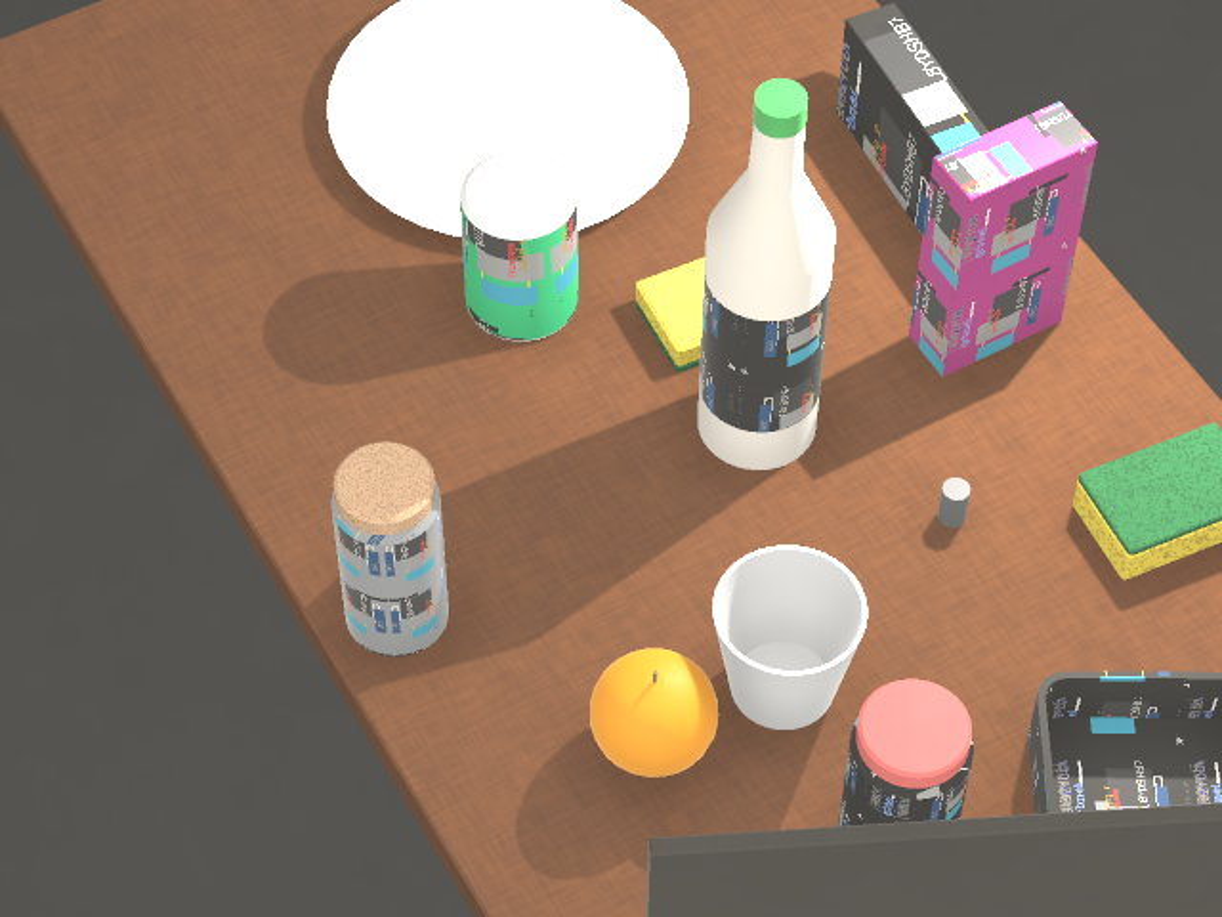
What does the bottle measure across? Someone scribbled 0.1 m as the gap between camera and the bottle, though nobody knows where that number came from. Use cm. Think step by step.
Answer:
Depth: about 172.5 cm
Endpoints: (706, 269), (831, 278)
Span in the image = sqrt((831 - 706)^2 + (278 - 269)^2) = 125 px
Focal length: about 2930 px
Actual span = depth * span in the image / focal length = 172.5 * 125 / 2930 = 7.4 cm
